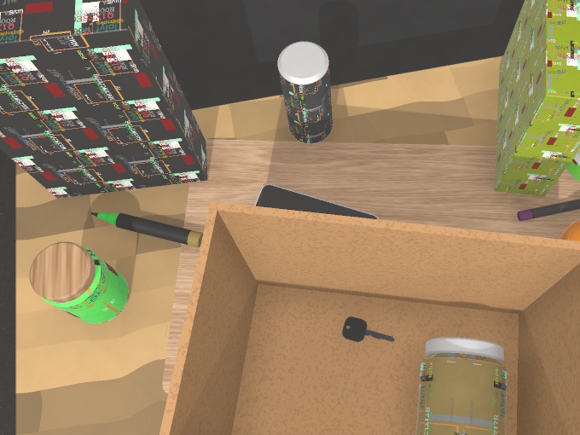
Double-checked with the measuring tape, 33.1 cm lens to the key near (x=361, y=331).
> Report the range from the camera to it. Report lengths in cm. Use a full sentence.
The key near (x=361, y=331) sits 33.1 cm from the camera.
